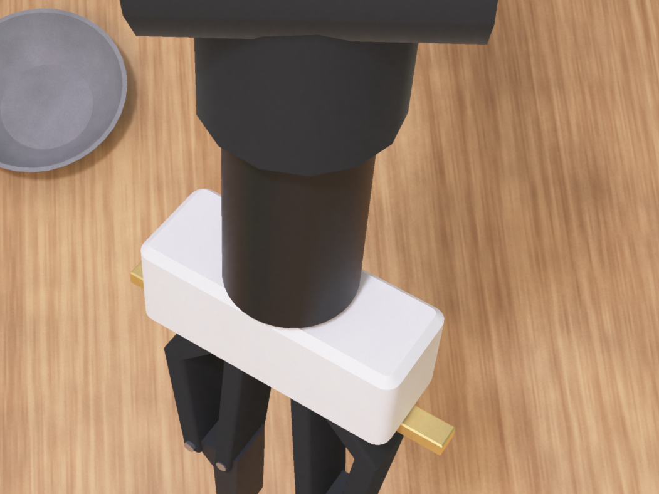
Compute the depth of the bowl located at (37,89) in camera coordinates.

34.6 inches

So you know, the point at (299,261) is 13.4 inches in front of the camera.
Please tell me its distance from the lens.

13.4 inches

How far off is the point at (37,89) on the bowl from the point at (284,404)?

9.9 inches

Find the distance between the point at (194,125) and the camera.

31.8 inches

